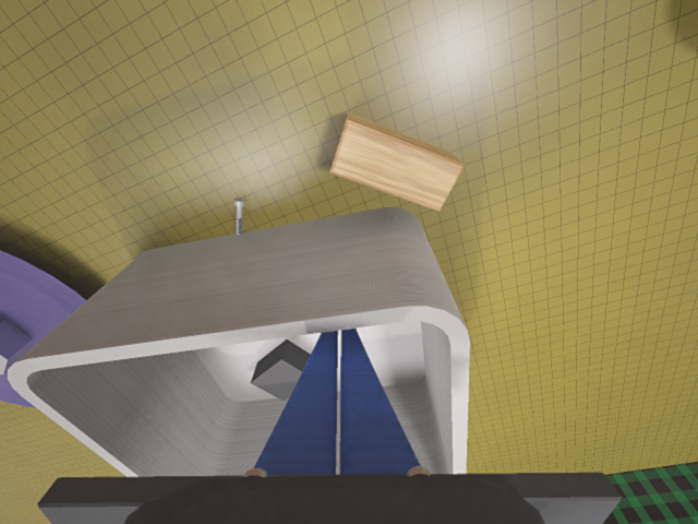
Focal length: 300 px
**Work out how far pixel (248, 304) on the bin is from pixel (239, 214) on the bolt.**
Approximately 0.073 metres.

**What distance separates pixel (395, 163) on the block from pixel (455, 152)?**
Approximately 0.045 metres.

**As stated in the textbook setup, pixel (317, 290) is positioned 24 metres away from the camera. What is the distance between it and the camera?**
I think there's been a mix-up: it looks like 0.119 metres, not 24 metres.

